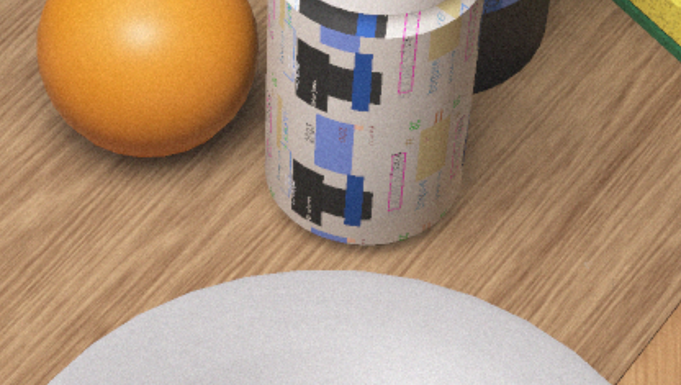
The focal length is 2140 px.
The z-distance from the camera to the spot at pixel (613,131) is 74.9 centimetres.
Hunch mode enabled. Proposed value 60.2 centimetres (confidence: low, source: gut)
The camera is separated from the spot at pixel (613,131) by 74.9 centimetres.
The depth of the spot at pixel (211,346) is 66.4 centimetres.
